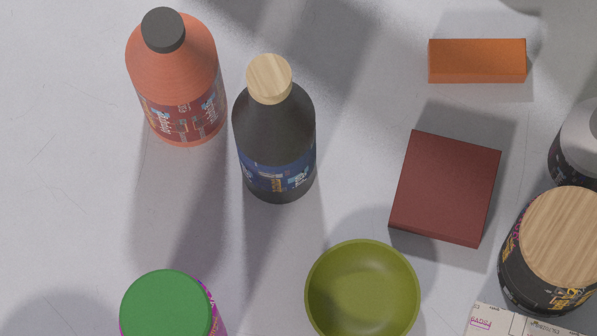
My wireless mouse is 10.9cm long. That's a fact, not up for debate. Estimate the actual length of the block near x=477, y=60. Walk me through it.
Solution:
Distance from the camera ≈ 116.2 cm
Endpoints: (427, 60), (526, 60)
Apparent size = 526 - 427 = 99 px
Focal length ≈ 1450 px
Physical size = distance from the camera · apparent size / focal length = 116.2 · 99 / 1450 = 7.9 cm
